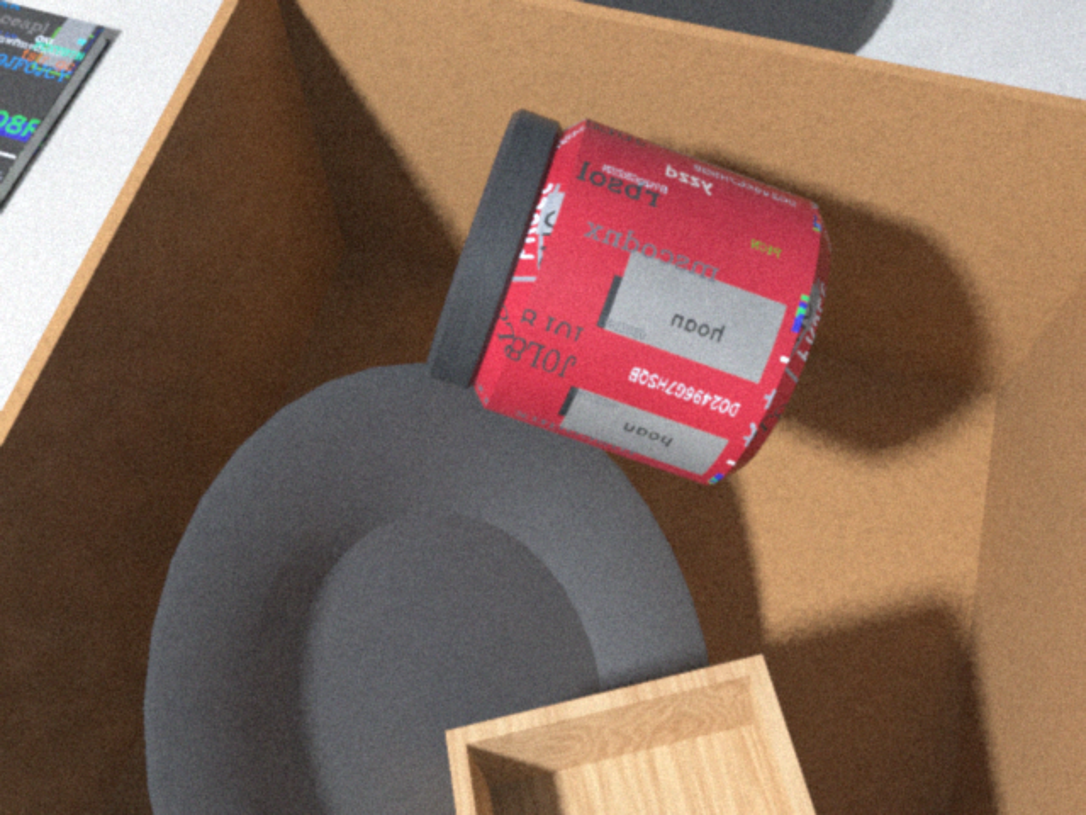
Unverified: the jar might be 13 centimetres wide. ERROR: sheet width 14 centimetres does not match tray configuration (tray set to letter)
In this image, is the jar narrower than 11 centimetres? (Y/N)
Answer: Y
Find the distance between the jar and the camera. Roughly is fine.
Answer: 30 centimetres
